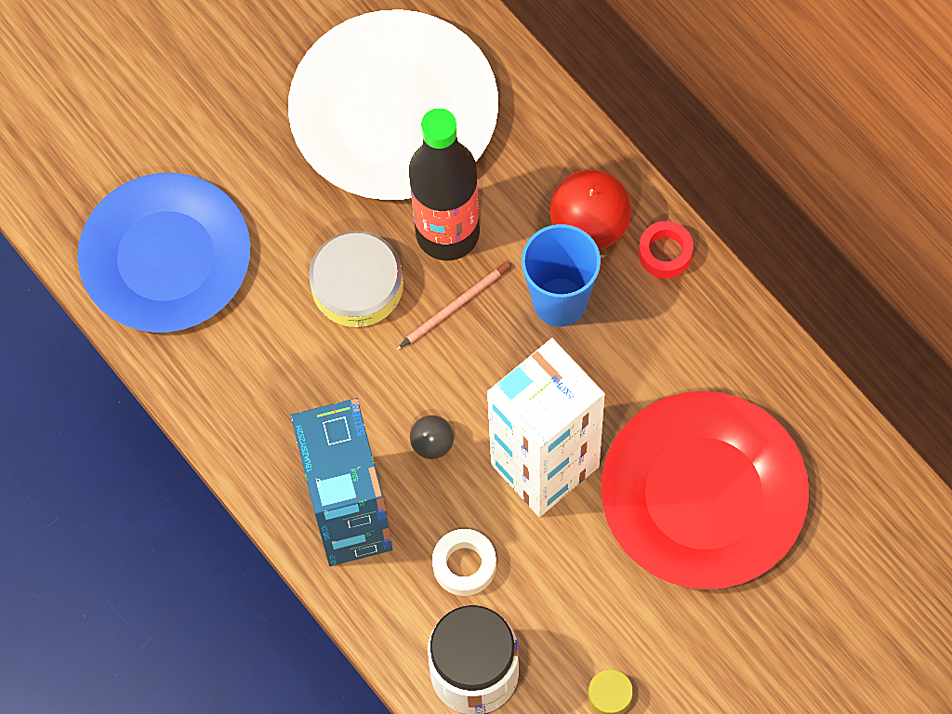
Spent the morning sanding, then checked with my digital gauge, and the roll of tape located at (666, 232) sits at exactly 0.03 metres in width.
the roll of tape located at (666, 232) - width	0.03 metres
